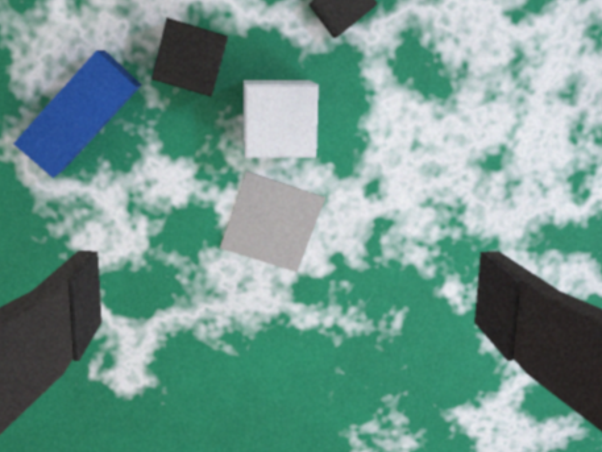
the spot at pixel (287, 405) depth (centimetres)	44.3
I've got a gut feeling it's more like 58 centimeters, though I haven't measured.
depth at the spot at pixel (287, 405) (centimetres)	44.3
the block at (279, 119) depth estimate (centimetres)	34.3
